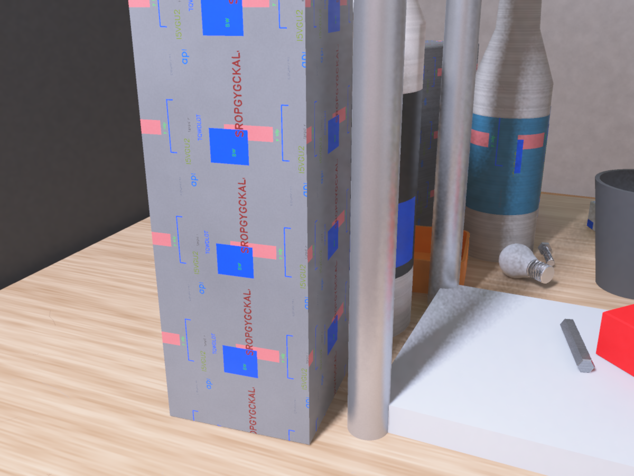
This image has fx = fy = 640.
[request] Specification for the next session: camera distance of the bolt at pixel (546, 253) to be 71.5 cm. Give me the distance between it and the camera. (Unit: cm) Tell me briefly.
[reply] Somewhere near 51.5 cm.
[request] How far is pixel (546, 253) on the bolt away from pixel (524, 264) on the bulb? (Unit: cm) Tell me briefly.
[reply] Roughly 5.7 cm.
